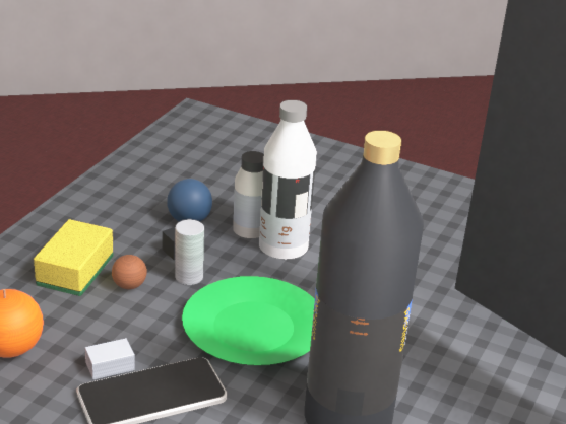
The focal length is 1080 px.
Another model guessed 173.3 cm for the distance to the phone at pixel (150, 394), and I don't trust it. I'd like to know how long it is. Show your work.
Distance ≈ 107.1 cm
Opposite edges: (83, 410), (218, 378)
Apparent span = sqrt((218 - 83)^2 + (410 - 378)^2) = 139 px
Real span = distance * apparent span / focal length = 107.1 * 139 / 1080 = 13.8 cm
